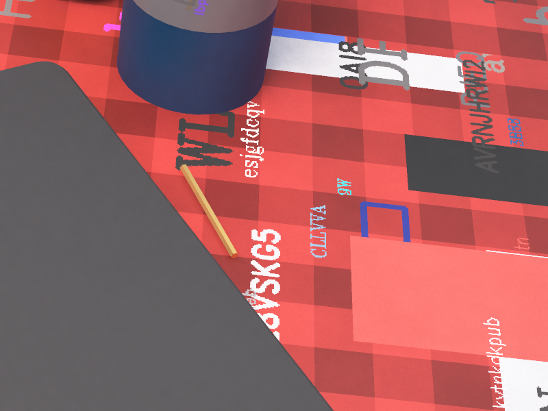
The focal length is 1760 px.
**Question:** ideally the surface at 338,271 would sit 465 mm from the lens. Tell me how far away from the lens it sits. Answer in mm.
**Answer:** Around 637 mm

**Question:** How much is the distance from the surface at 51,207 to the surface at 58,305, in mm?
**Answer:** Around 49 mm

